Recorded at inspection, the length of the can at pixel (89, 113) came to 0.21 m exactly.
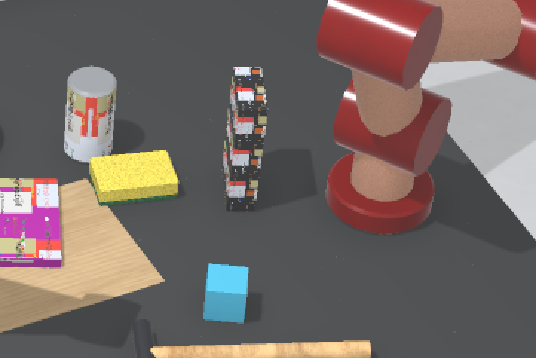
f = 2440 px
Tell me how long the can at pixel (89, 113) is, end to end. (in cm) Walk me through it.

Physical size ≈ 21.0 cm (as stated)
Answer: 21.0 cm
